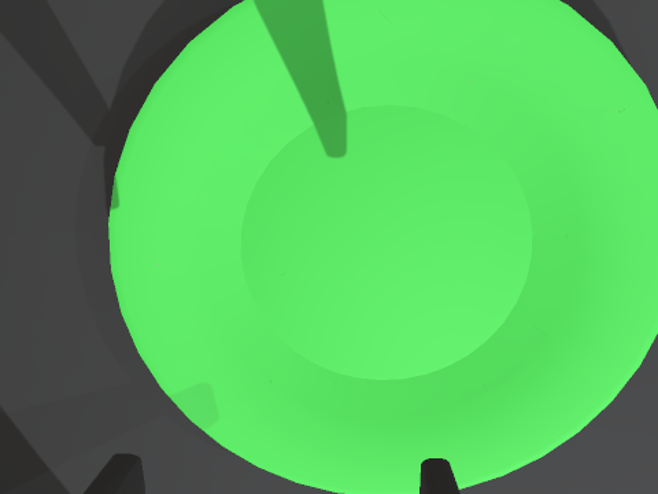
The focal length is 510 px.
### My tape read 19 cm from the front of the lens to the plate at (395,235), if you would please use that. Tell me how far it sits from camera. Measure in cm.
19 cm

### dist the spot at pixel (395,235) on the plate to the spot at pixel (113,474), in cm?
around 12 cm

